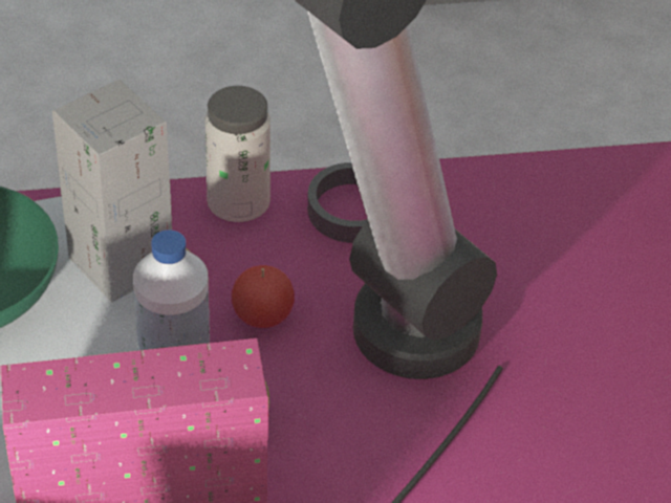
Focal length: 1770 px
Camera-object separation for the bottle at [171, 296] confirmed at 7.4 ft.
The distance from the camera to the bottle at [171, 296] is 7.4 ft.
